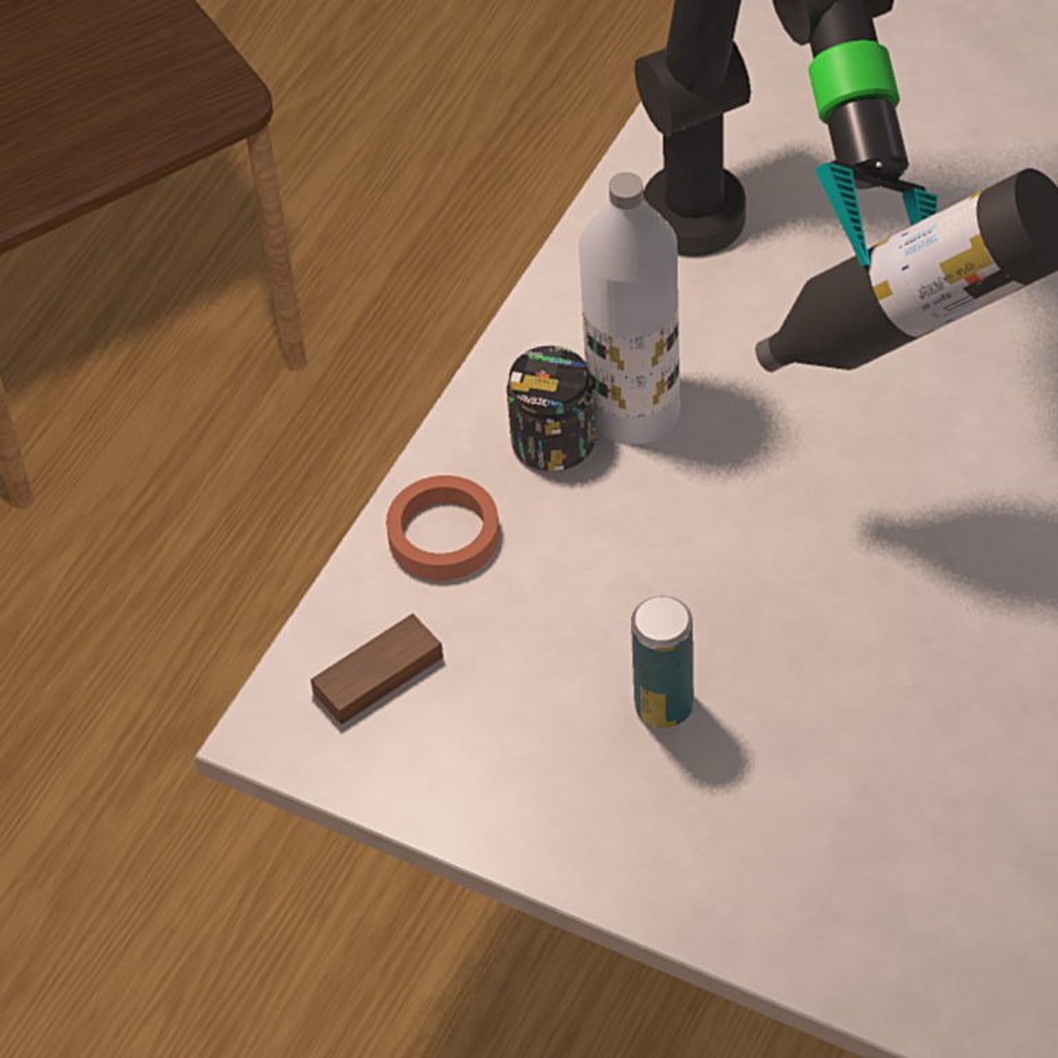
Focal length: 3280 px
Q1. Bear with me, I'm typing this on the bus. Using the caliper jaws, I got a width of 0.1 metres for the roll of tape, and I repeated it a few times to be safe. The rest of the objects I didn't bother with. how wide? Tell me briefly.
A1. 0.1 metres wide.

